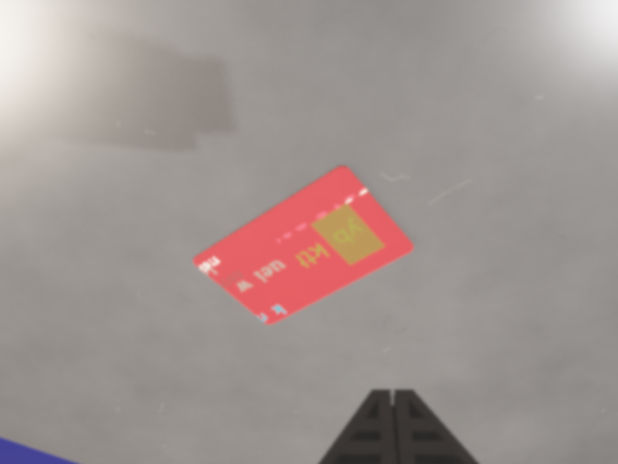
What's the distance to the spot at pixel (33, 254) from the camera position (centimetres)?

25.3 cm

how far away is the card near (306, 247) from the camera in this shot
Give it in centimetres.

24.2 cm

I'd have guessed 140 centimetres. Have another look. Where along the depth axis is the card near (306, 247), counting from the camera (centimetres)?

24.2 cm

